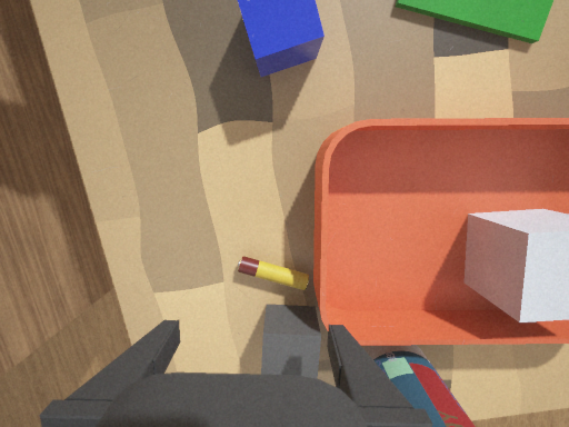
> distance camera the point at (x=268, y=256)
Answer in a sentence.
The distance between the lens and the point at (x=268, y=256) is 19.1 cm.
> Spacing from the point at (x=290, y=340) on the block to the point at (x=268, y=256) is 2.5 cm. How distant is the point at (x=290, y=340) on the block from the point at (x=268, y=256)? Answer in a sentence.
The direct distance between the point at (x=290, y=340) on the block and the point at (x=268, y=256) works out to 2.5 cm.
